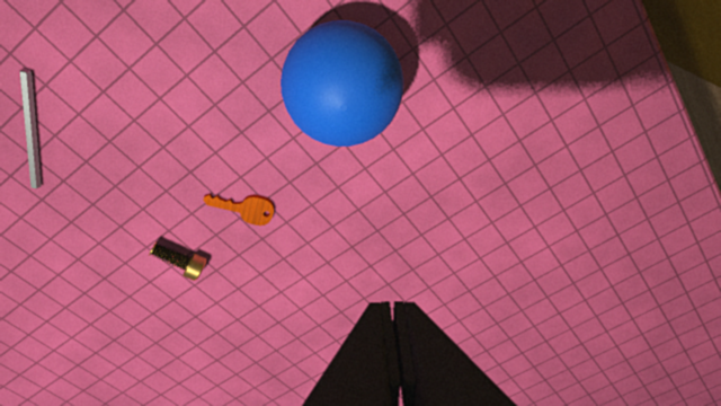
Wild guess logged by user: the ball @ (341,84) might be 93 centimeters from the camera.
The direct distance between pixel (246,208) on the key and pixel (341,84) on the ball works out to 11.9 centimeters.
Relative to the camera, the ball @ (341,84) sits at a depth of 20.5 centimeters.
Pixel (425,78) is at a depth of 26.2 centimeters.
